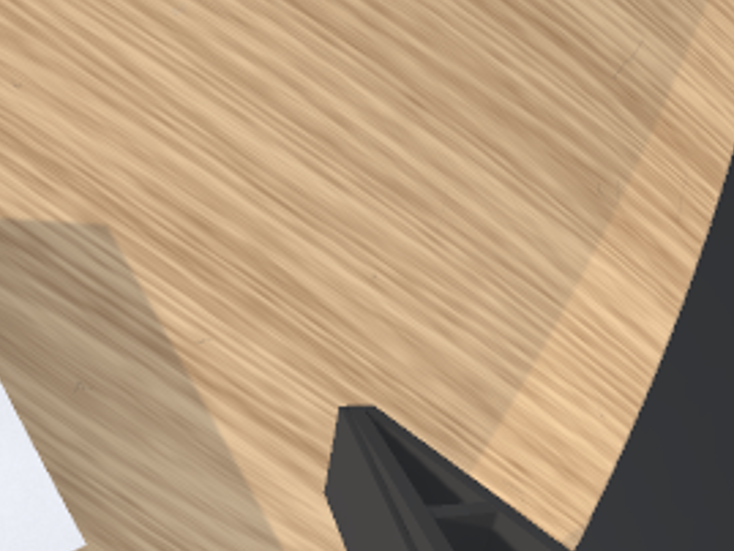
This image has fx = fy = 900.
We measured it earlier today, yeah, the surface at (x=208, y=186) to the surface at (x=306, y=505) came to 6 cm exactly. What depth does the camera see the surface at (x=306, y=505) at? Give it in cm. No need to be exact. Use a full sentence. Measured from the camera, the surface at (x=306, y=505) is 16 cm away.
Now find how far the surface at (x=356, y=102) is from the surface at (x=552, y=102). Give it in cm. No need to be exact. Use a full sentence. The segment joining the surface at (x=552, y=102) and the surface at (x=356, y=102) has a length of 5 cm.
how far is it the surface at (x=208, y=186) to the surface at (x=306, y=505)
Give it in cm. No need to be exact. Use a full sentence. Going straight from the surface at (x=208, y=186) to the surface at (x=306, y=505) covers 6 cm.
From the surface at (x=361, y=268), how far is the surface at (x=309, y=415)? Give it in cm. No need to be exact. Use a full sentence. The segment joining the surface at (x=361, y=268) and the surface at (x=309, y=415) has a length of 3 cm.
